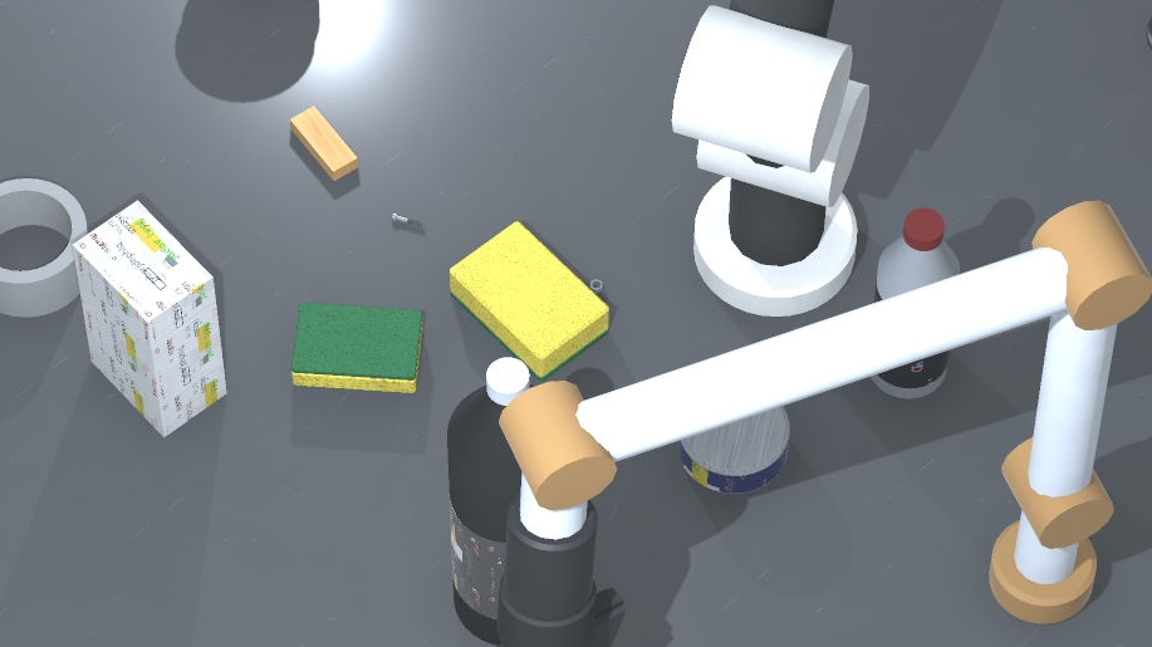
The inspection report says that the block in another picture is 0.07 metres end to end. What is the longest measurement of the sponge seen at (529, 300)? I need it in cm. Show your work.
Depth ≈ 353.3 cm
Endpoints: (477, 250), (582, 352)
Size in pixels = sqrt((582 - 477)^2 + (352 - 250)^2) = 146 px
Focal length ≈ 4540 px
Real size = depth * size in pixels / focal length = 353.3 * 146 / 4540 = 11.4 cm
